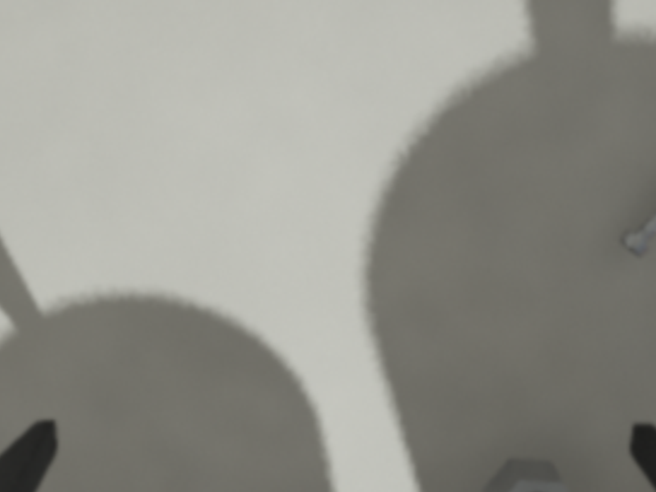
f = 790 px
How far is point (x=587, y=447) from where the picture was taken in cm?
The camera is 17.1 centimetres from point (x=587, y=447).
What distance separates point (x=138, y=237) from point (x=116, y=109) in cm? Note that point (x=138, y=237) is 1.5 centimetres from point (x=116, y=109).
I get 1.5 centimetres.
